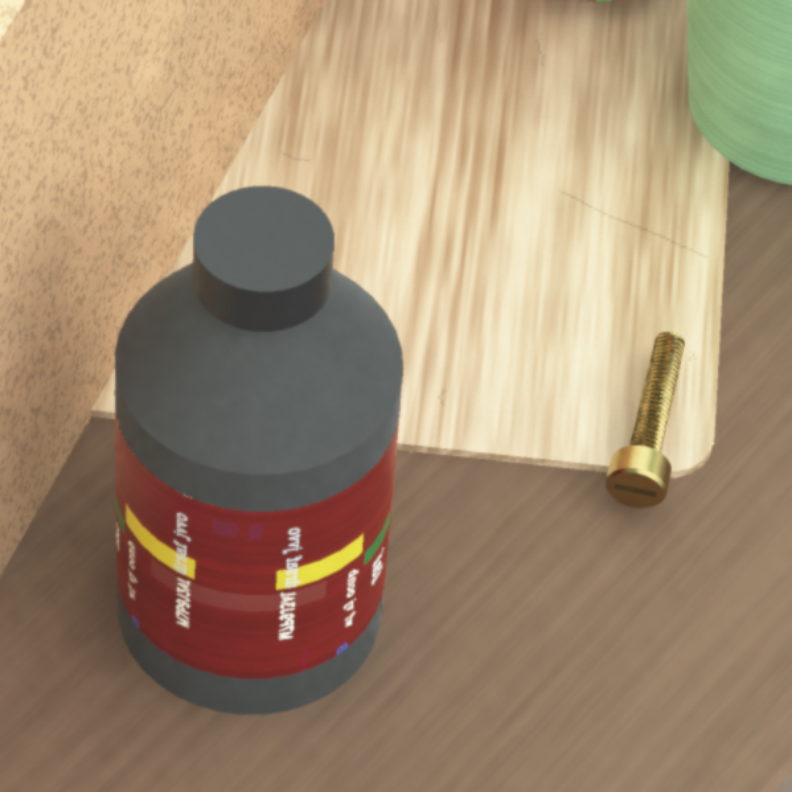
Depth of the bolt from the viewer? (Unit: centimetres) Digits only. 87.1
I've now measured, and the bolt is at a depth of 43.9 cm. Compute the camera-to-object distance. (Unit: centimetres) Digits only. 43.9
